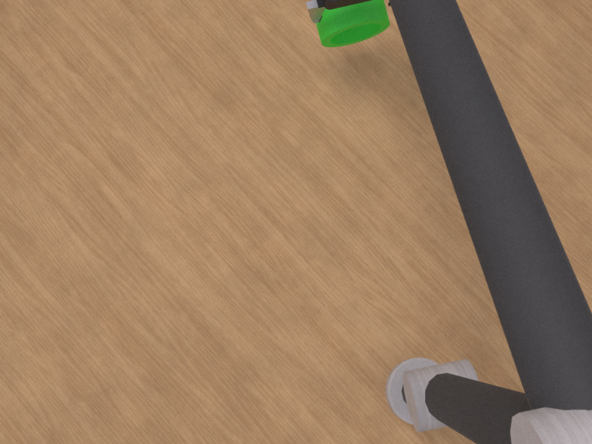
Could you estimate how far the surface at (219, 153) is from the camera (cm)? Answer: 110.9 centimetres
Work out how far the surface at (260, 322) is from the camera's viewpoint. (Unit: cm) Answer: 104.7 centimetres
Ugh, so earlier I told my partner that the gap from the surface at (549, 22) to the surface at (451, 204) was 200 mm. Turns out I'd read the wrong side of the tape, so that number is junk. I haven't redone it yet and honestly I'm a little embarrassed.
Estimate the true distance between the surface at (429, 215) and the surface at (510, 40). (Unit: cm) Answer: 34.9 centimetres
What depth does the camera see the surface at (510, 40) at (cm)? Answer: 114.9 centimetres
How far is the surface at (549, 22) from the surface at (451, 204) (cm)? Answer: 37.9 centimetres
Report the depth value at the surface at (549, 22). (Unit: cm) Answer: 115.6 centimetres
